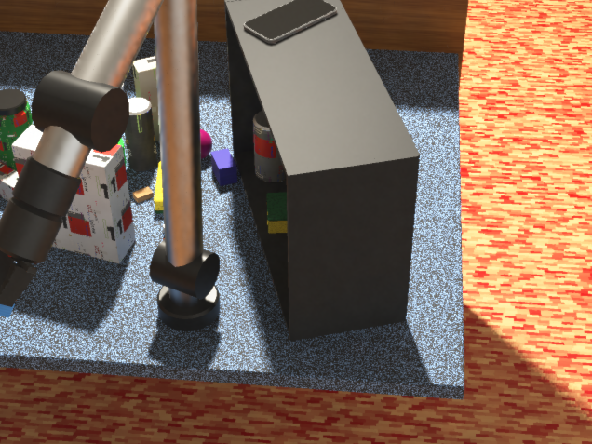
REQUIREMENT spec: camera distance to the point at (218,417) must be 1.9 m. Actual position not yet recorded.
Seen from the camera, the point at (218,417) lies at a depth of 2.45 m.
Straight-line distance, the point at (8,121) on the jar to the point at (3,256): 0.71 m.
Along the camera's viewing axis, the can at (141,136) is 1.96 m out.
